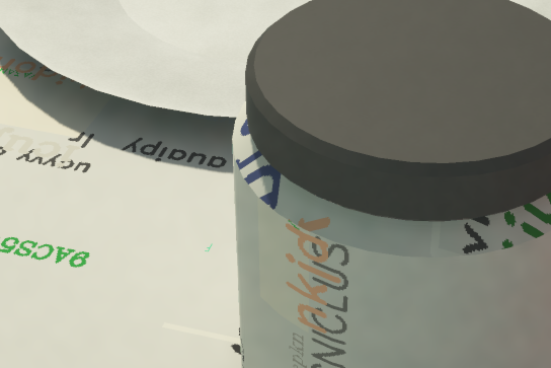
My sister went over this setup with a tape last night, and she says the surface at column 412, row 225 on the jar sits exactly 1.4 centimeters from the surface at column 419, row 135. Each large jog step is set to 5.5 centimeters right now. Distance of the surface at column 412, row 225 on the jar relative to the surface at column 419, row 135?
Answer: Using the given value, 1.4 centimeters.
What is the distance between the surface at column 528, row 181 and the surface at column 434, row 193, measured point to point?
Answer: 1.5 centimeters
